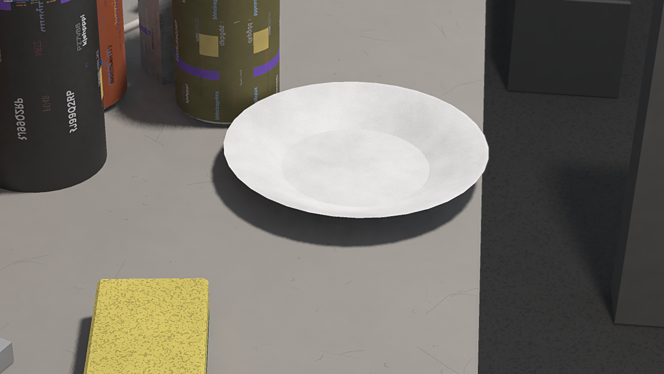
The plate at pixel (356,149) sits 1009mm from the camera.
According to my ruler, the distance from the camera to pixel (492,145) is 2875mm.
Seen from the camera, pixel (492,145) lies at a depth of 2875mm.
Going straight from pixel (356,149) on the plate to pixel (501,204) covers 1714mm.
